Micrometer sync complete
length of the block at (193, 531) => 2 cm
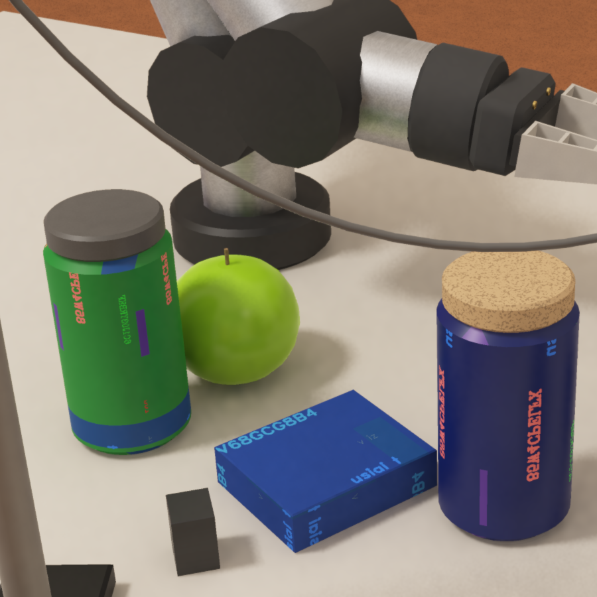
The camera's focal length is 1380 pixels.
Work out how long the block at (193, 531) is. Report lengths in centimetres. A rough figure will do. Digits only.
2
